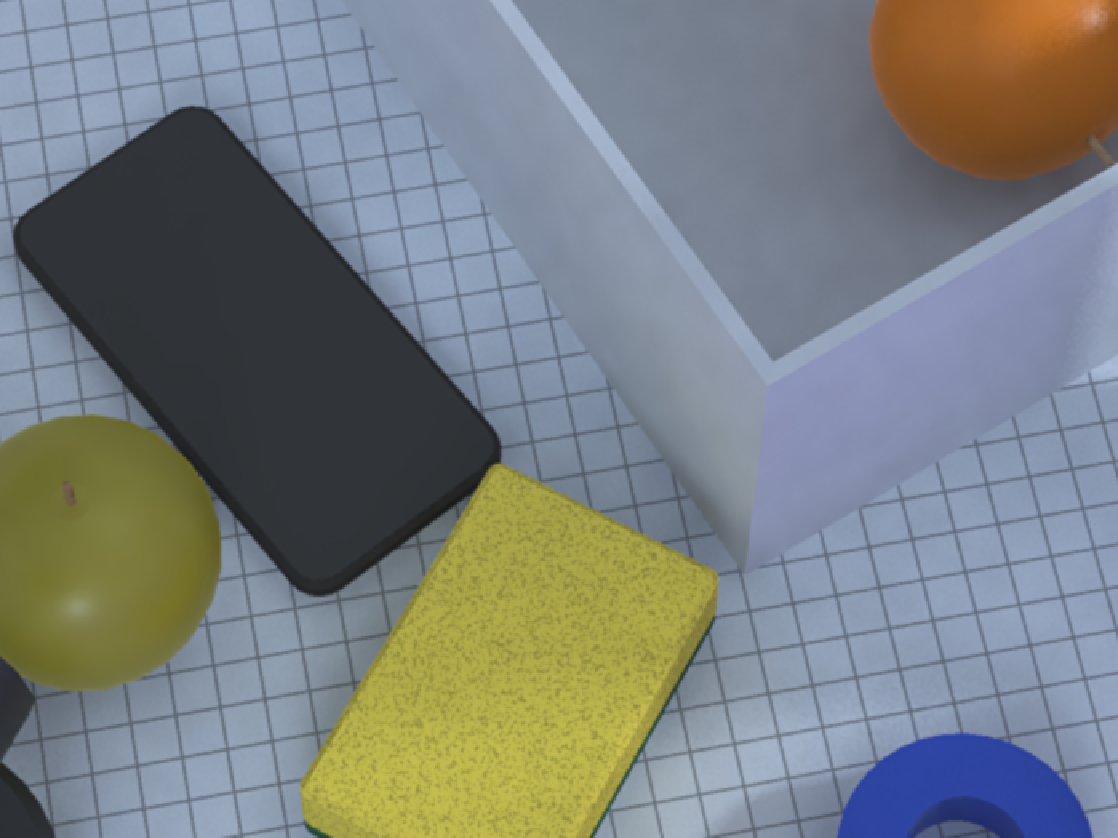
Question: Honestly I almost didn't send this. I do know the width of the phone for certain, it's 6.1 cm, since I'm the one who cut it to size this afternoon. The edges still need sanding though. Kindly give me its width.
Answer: 6.1 cm

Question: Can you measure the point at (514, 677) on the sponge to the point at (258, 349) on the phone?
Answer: 11.2 cm

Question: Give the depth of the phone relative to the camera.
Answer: 96.9 cm

